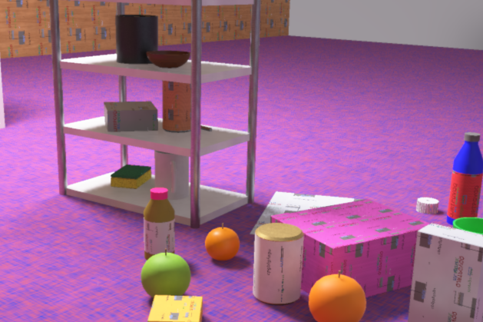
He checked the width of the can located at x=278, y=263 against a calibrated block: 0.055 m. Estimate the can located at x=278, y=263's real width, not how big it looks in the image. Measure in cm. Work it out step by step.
Actual size = 5.5 cm (from the question)
Answer: 5.5 cm
